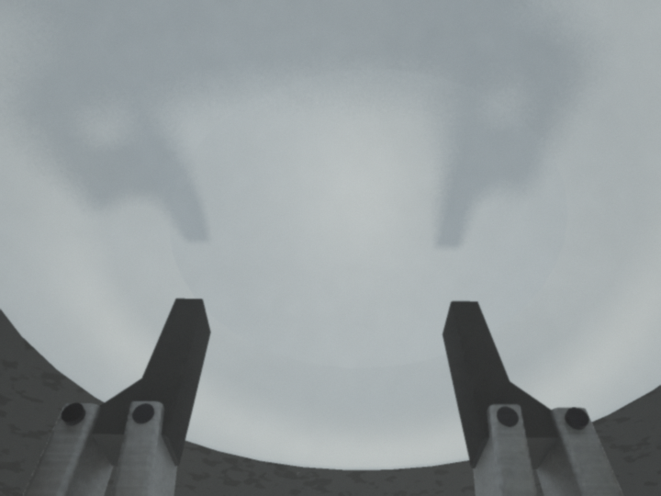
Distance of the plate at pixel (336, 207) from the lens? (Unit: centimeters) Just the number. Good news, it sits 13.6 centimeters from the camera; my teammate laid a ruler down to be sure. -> 13.6
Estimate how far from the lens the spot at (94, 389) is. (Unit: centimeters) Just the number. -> 16.4
